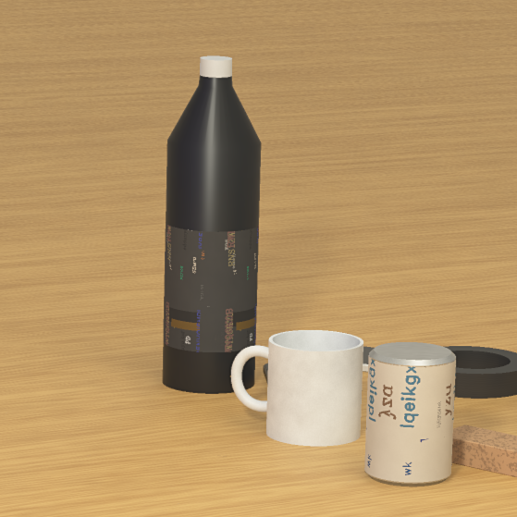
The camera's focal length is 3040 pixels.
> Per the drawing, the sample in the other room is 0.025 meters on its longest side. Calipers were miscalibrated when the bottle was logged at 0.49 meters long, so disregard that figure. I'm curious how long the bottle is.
Approximately 0.32 meters.
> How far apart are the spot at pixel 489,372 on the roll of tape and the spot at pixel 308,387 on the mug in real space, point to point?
Approximately 0.26 meters.
